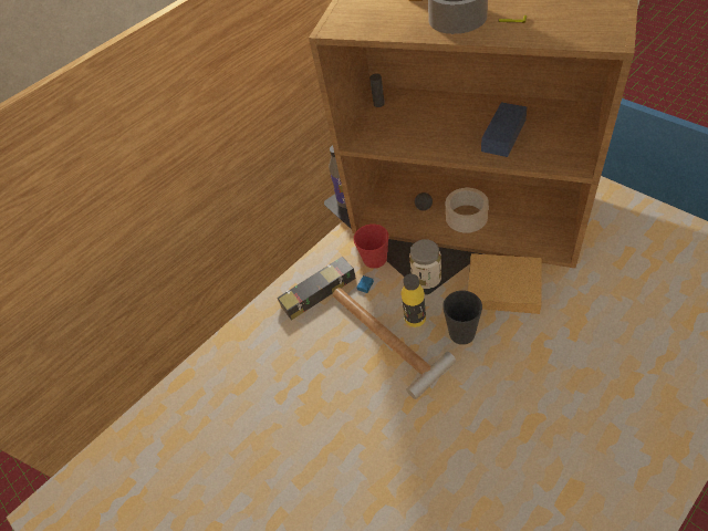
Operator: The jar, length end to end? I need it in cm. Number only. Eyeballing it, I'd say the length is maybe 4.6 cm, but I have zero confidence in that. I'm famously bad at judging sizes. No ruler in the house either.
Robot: 10.6
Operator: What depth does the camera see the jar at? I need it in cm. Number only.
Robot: 114.3
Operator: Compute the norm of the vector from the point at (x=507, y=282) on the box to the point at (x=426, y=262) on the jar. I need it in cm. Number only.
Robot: 17.3
